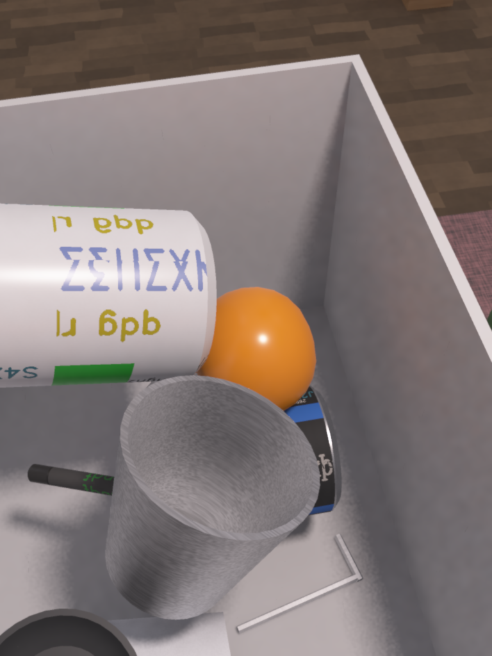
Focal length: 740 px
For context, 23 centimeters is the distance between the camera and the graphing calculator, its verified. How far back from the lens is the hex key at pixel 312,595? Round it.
44 centimeters
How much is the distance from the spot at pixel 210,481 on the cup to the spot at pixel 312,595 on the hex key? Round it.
14 centimeters
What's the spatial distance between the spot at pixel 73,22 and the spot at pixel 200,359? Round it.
217 centimeters
